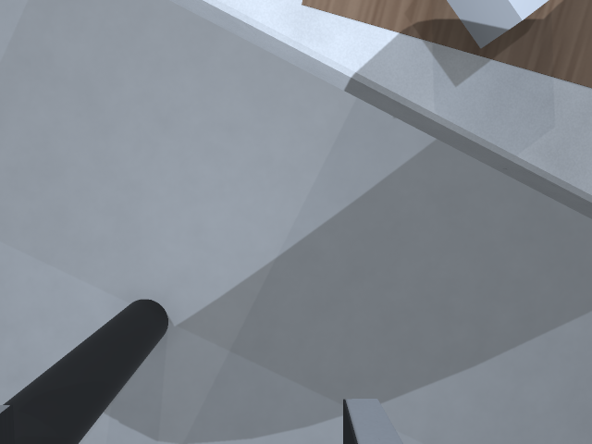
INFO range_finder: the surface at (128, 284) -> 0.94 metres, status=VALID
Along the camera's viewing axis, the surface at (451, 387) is 0.97 metres out.
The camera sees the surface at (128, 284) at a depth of 0.94 metres.
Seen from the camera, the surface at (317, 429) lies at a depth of 0.97 metres.
